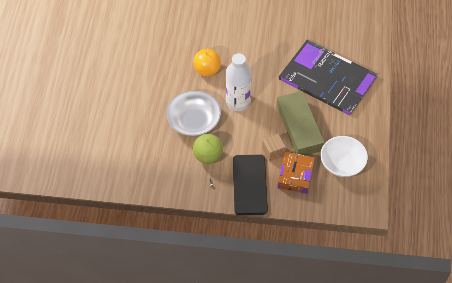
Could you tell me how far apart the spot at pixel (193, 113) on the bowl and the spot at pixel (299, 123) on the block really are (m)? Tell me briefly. 0.25 meters or so.
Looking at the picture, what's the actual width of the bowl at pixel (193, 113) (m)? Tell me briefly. Around 0.12 meters, I'd say.
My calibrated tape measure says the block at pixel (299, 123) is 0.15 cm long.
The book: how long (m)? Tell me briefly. Roughly 0.19 meters at its longest.
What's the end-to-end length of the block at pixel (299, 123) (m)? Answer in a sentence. 0.15 cm can't be right. It looks like about 0.15 meters.
